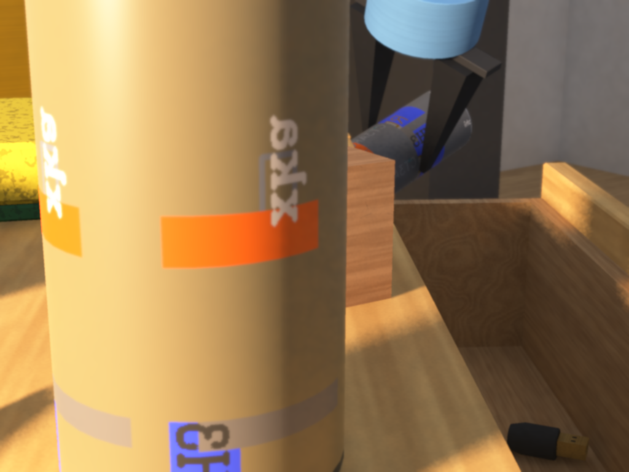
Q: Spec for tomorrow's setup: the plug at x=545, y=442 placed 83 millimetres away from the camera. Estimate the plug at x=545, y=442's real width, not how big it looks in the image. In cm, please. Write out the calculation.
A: Distance ≈ 42.4 cm
Edges: (544, 459), (550, 426)
Apparent span = √((550 − 544)² + (459 − 426)²) = 34 px
Focal length ≈ 1030 px
Physical span = distance × apparent span ÷ focal length = 42.4 × 34 ÷ 1030 = 1.4 cm
